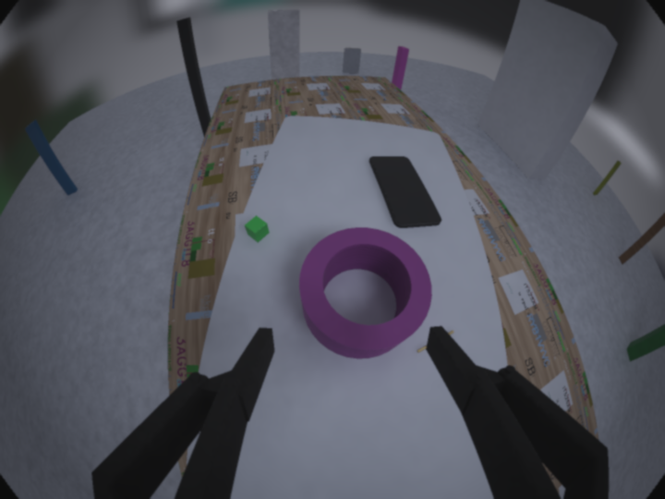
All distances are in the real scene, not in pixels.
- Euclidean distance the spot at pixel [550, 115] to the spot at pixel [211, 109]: 292.1 cm
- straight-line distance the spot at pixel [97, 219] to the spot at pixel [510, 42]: 350 cm
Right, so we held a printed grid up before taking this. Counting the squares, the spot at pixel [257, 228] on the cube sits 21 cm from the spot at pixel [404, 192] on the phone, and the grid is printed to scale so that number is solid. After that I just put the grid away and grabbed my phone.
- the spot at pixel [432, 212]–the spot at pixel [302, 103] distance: 41 cm
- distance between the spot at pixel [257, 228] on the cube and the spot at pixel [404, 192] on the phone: 21 cm
